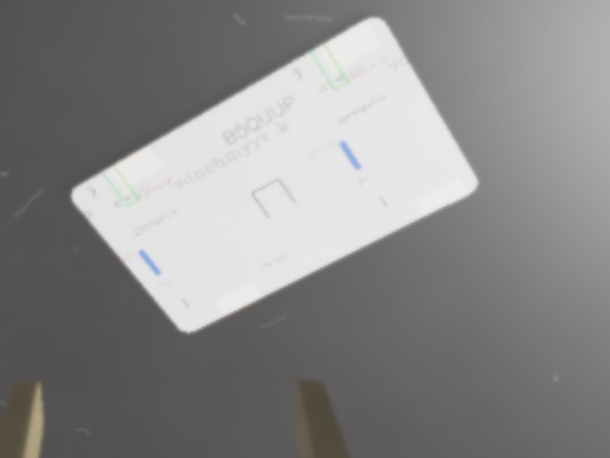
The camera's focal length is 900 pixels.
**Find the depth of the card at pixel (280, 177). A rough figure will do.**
22 centimetres

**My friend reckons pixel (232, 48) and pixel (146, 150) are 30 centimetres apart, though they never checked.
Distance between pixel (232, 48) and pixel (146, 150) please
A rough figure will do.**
3 centimetres

